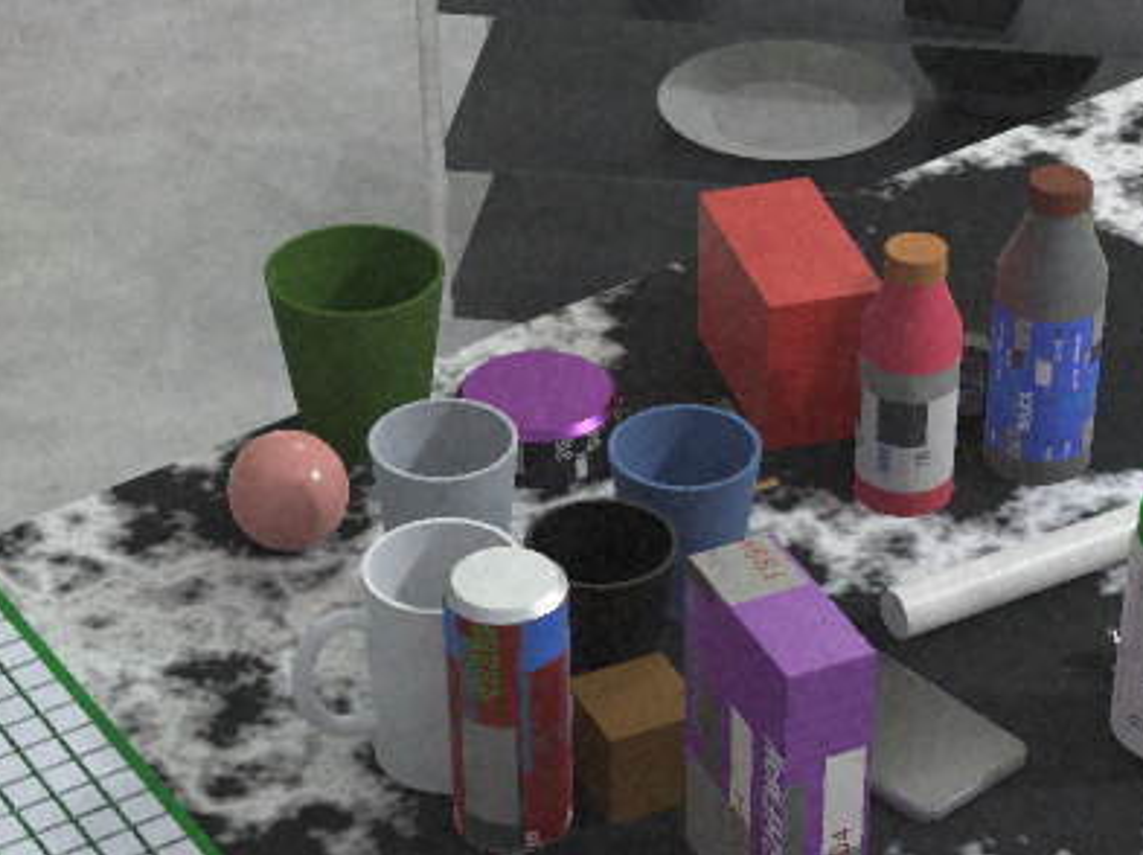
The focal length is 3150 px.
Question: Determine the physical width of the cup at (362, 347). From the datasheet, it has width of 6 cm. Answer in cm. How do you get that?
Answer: Physical size ≈ 6.0 cm (as stated)
So the width is 6.0 cm.
